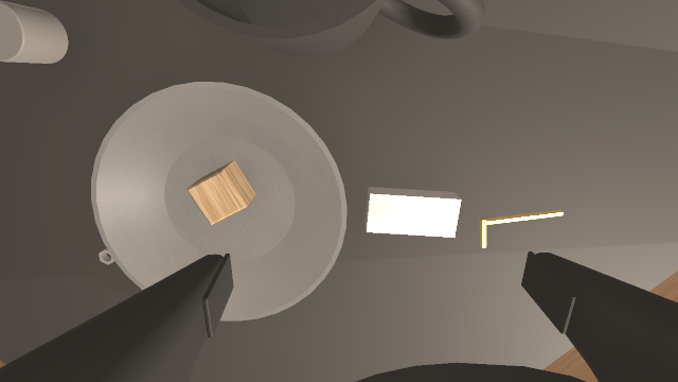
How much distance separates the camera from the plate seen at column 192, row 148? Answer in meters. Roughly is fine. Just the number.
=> 0.22
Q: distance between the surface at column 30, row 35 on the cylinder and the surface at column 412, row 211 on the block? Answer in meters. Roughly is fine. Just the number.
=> 0.22
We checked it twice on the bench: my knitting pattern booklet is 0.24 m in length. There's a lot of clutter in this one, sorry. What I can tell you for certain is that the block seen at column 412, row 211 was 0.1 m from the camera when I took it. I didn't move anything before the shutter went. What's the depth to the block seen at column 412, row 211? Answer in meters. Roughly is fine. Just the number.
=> 0.1
